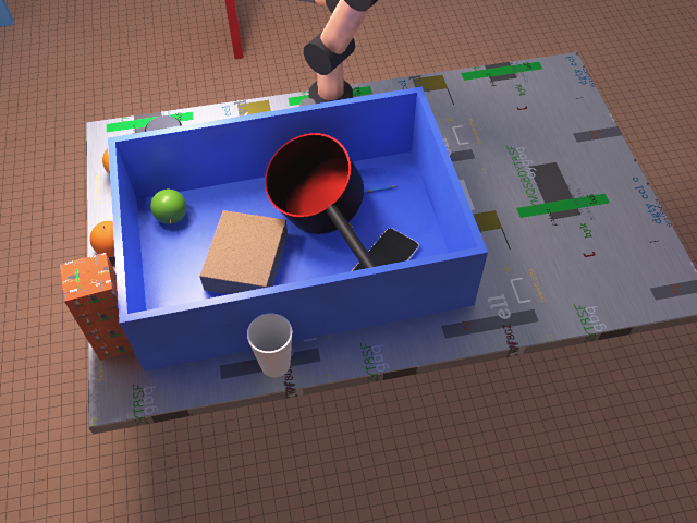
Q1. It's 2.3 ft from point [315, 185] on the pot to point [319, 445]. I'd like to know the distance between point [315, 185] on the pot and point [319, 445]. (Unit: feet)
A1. 2.3 ft

